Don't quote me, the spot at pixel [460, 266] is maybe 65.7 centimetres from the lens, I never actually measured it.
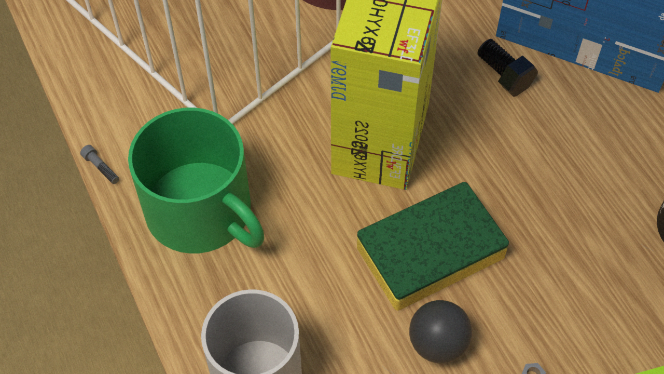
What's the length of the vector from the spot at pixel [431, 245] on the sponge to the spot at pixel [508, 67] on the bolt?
19.1 centimetres
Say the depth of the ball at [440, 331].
73.7 centimetres
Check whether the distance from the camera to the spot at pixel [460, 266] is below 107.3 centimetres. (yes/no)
yes
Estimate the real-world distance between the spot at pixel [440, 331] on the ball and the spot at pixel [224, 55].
34.9 centimetres
